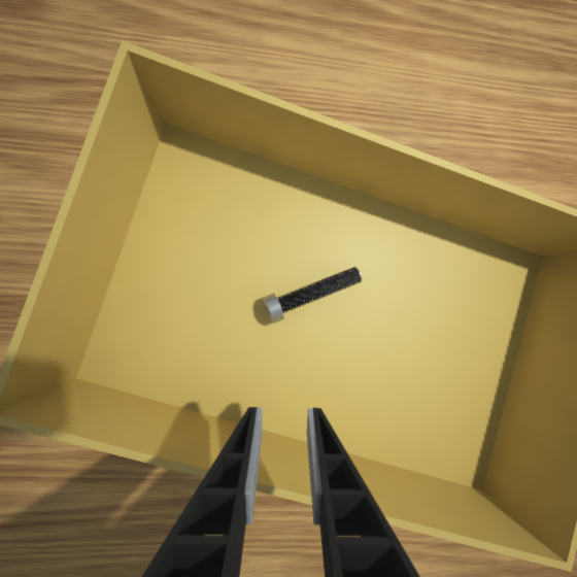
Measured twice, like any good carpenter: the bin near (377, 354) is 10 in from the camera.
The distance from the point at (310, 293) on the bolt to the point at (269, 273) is 1.6 in.
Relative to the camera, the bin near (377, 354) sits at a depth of 10 in.
